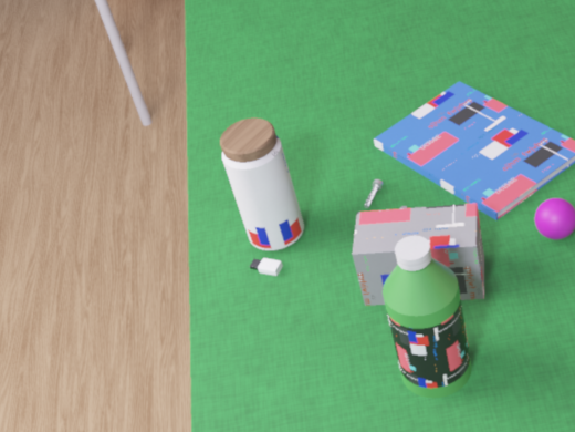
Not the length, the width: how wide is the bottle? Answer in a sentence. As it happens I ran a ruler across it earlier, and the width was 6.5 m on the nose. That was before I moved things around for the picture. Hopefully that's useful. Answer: 6.5 m can't be right. It looks like about 6.5 cm.
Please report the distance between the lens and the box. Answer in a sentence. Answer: I'd estimate 109.7 cm.
